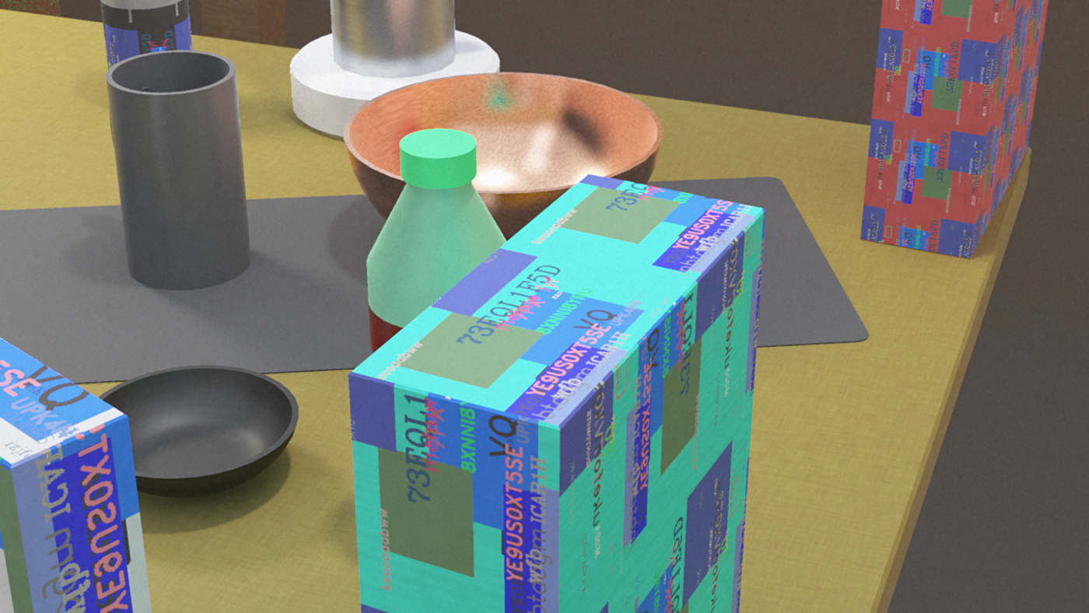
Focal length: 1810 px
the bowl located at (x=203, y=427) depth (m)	0.83
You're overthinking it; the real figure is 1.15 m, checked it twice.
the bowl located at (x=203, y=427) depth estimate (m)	1.15
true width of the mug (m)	0.09
